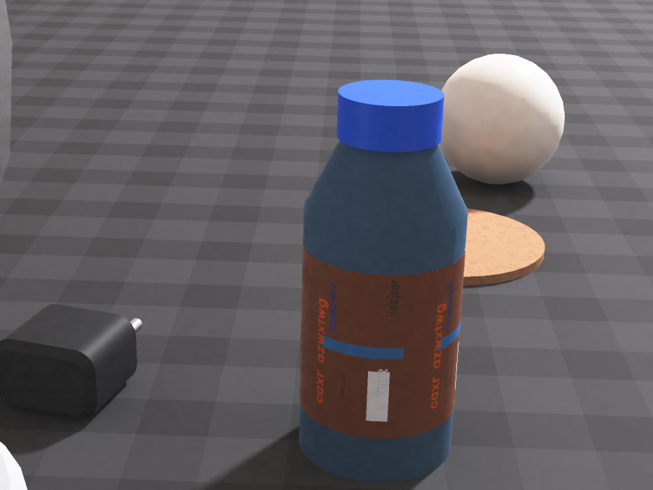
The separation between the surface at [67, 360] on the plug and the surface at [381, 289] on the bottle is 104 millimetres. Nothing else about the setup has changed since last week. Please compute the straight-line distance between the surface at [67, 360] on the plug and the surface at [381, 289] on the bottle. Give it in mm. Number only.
104
